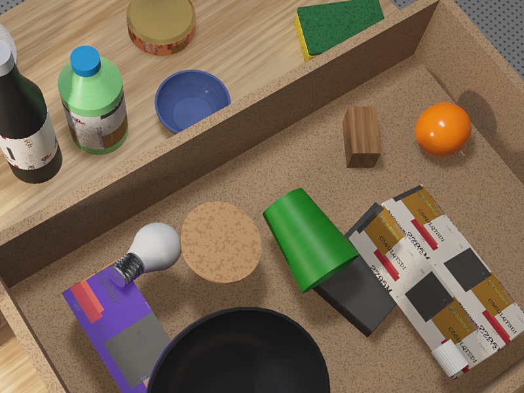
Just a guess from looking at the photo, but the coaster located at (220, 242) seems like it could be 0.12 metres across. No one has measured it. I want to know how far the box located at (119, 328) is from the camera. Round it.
0.79 metres
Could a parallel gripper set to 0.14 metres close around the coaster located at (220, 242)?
Yes
